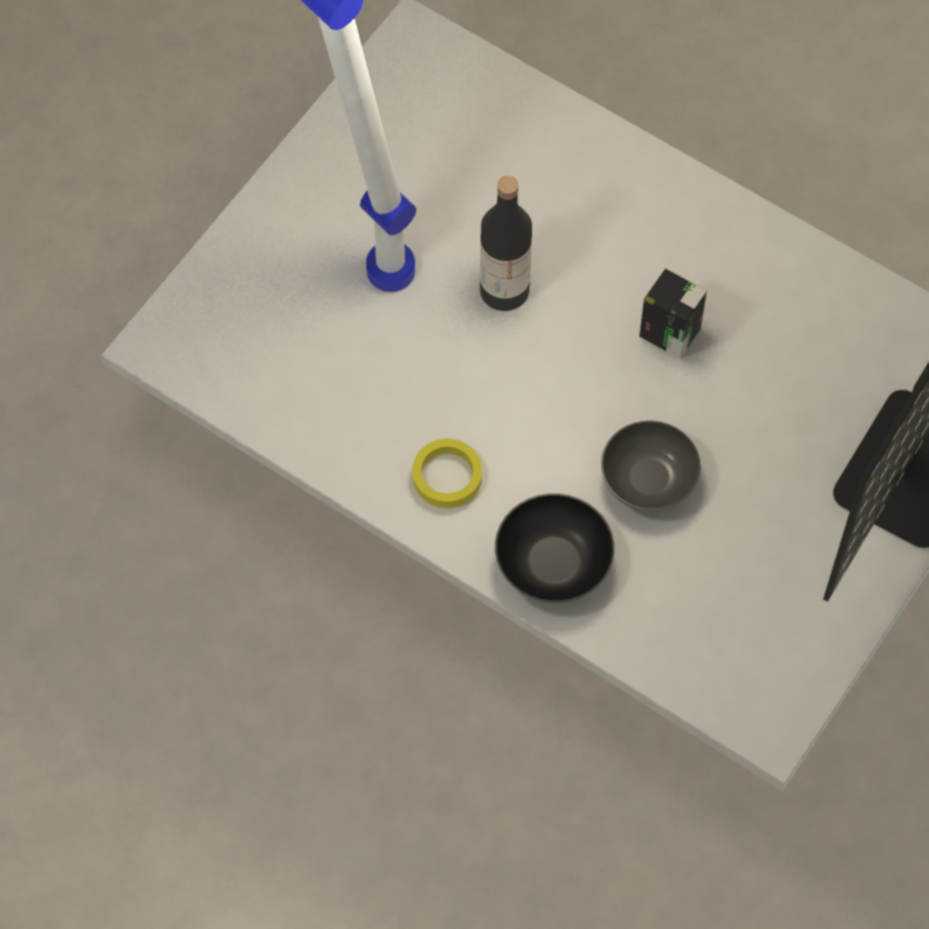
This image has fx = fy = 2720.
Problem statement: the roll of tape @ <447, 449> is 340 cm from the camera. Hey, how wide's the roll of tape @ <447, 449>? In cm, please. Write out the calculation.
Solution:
Depth ≈ 340.0 cm (from the question)
Edges: (412, 473), (481, 473)
Span in the image = 481 − 412 = 69 px
Actual span = depth × span in the image ÷ focal length = 340.0 × 69 ÷ 2720 = 8.6 cm
